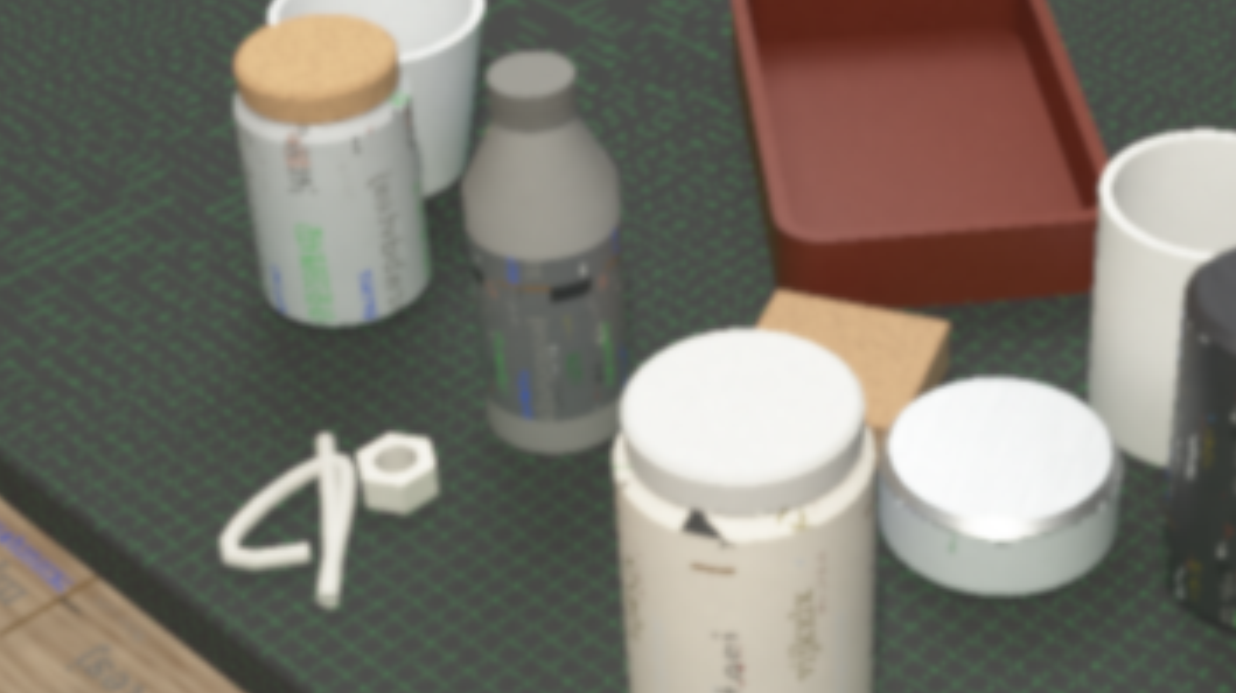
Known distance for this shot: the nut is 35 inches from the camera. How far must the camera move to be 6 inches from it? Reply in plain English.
It works out to 29 inches.
